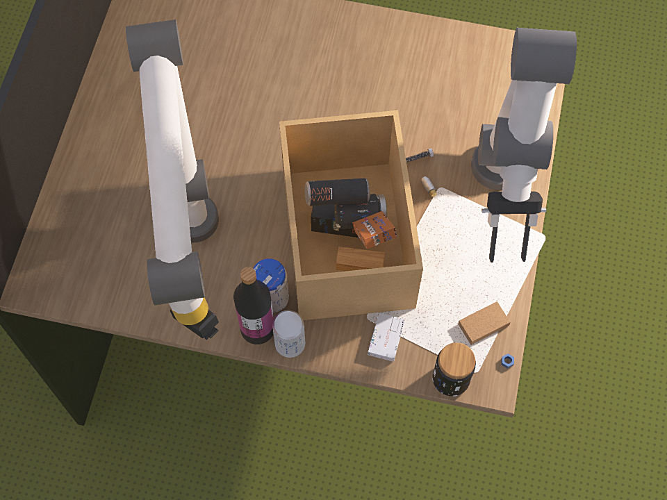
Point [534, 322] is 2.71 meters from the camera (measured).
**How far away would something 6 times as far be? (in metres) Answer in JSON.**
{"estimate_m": 16.26}

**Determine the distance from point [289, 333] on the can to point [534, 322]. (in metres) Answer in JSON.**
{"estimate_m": 1.07}

